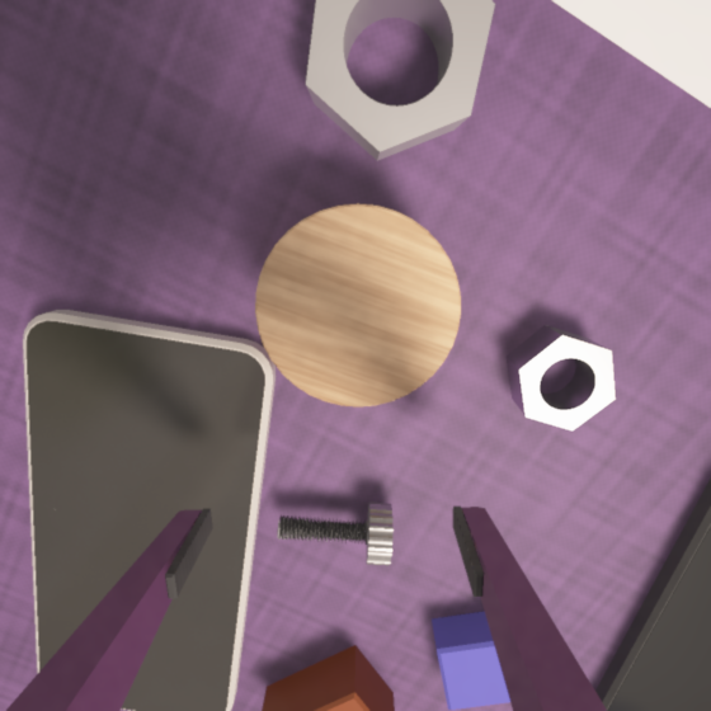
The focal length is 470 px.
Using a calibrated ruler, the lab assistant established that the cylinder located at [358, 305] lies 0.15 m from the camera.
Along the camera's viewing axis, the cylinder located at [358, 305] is 0.15 m out.
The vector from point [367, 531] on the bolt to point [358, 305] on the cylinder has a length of 0.11 m.
